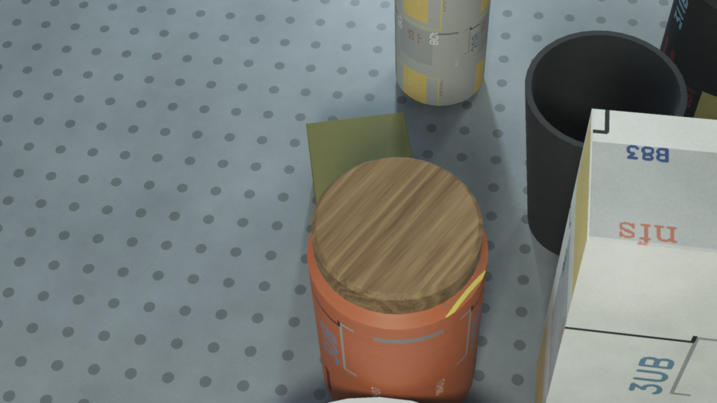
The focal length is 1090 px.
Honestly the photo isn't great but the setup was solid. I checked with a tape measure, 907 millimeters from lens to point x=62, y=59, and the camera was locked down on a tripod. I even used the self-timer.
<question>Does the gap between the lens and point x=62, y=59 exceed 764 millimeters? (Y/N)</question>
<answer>Y</answer>
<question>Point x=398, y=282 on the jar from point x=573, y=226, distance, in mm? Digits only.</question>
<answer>95</answer>
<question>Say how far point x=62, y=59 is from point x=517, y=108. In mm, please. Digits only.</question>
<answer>377</answer>
